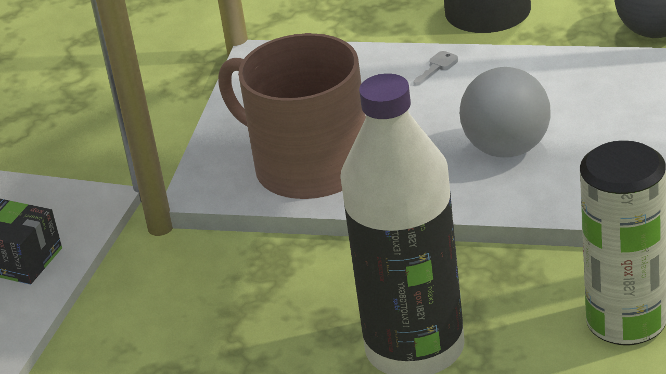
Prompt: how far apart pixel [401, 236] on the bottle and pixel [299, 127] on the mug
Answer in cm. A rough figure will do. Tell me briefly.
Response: Looks like 20 centimetres.

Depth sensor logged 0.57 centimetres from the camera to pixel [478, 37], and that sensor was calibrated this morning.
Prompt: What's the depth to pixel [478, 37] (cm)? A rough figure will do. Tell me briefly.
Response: 0.57 centimetres can't be right. It looks like about 151 centimetres.

